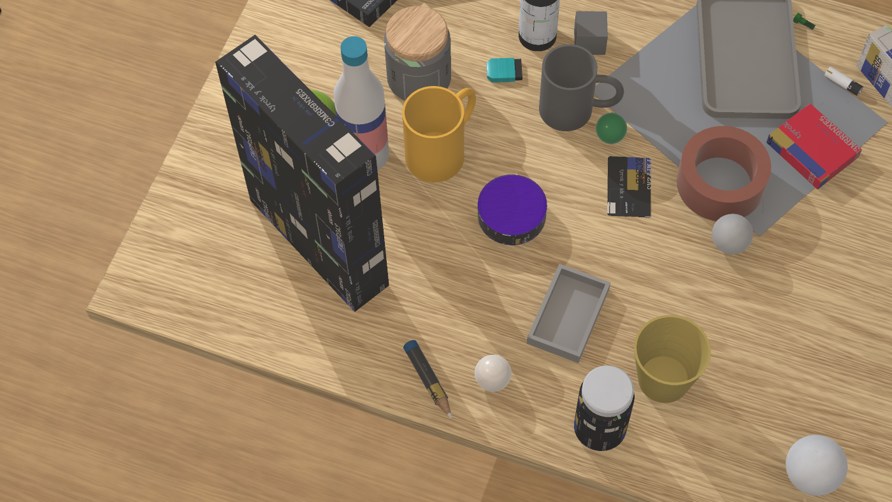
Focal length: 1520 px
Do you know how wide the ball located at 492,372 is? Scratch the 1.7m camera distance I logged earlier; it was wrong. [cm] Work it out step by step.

Distance: about 175.5 cm
Endpoints: (474, 373), (511, 373)
Apparent span = 511 - 474 = 37 px
True span = distance * apparent span / focal length = 175.5 * 37 / 1520 = 4.3 cm
